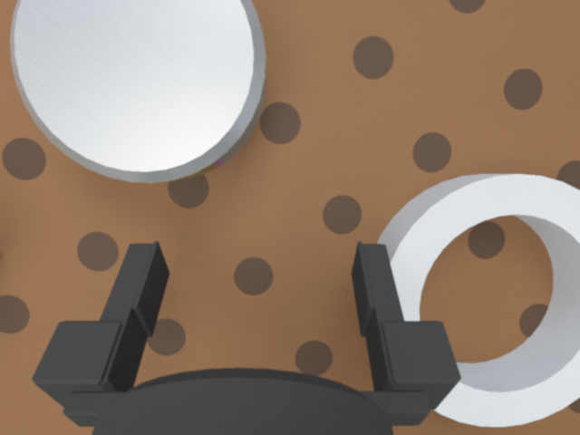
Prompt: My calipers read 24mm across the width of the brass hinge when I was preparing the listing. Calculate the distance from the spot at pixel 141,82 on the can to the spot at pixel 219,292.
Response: 93mm

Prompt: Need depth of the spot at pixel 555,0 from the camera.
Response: 161mm

